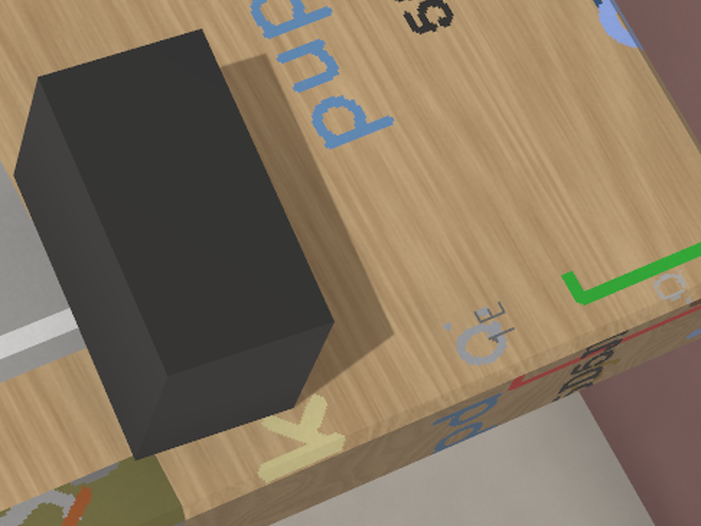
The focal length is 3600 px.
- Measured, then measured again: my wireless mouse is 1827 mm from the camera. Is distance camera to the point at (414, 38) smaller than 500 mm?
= No.
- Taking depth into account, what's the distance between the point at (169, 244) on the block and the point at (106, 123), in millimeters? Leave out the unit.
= 24
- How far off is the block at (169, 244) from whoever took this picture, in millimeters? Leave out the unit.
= 591
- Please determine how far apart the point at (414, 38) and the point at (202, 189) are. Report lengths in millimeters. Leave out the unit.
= 79
